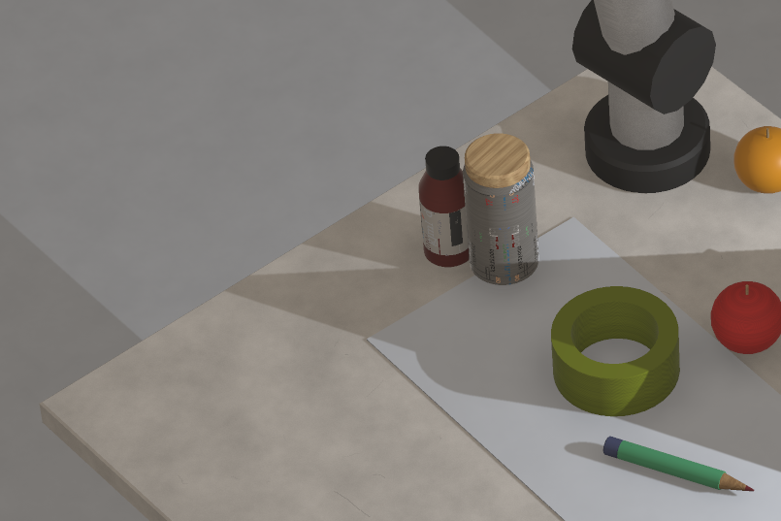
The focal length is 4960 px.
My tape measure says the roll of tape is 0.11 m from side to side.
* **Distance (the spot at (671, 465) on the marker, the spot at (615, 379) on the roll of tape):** 0.09 m
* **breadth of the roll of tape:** 0.11 m
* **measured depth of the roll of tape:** 4.3 m
